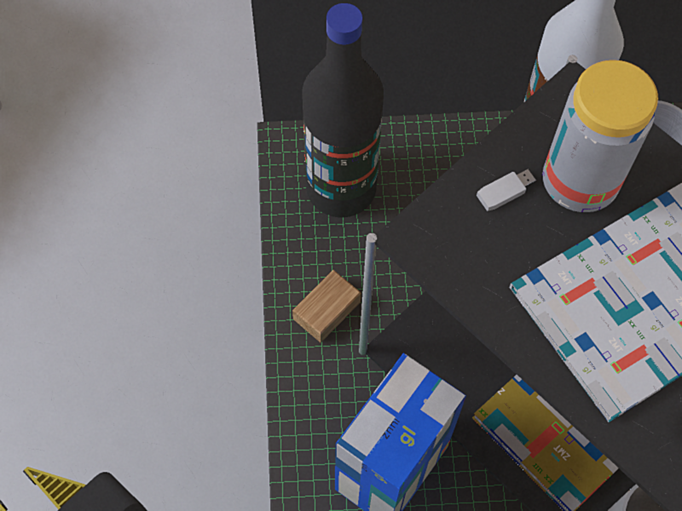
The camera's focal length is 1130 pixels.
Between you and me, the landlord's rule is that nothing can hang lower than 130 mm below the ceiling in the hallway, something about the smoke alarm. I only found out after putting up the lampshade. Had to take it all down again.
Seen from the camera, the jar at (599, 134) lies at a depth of 807 mm.
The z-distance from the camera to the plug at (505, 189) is 910 mm.
